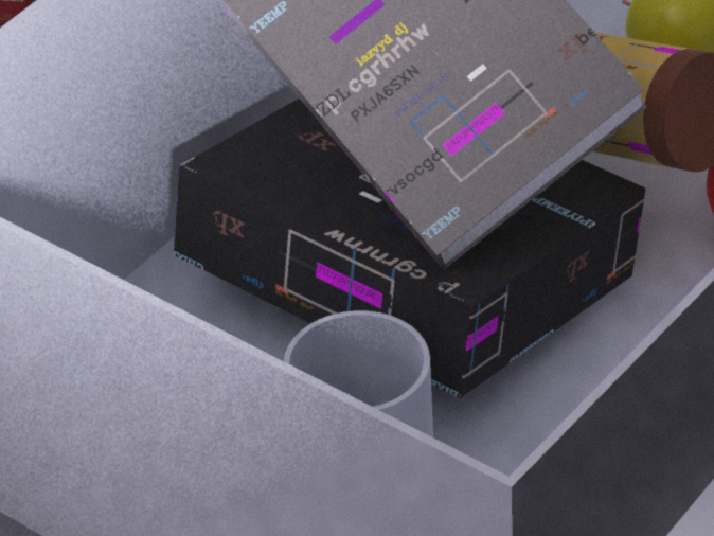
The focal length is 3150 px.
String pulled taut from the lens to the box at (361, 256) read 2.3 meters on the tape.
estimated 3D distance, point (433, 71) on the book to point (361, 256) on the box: 0.15 meters
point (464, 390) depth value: 2.29 meters
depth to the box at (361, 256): 2.3 meters
